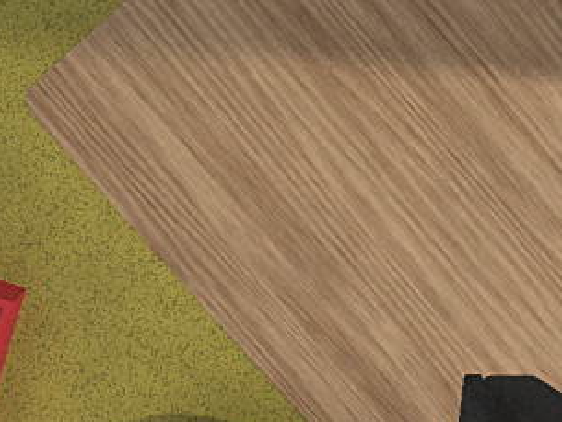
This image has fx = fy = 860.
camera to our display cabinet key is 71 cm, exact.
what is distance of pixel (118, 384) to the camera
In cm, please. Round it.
around 40 cm
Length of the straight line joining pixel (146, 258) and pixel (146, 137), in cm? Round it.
around 6 cm
